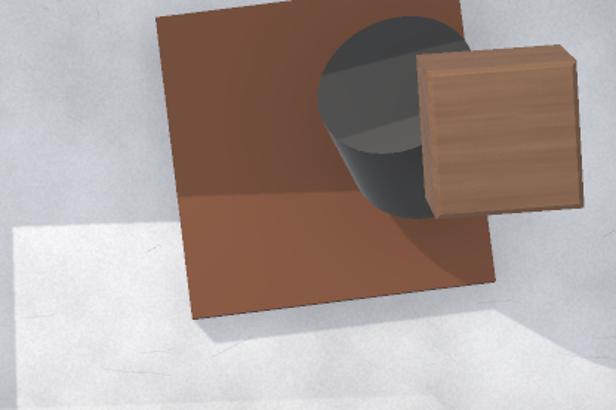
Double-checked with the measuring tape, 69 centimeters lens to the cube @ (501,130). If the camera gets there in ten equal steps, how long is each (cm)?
That would be 6.9 cm.
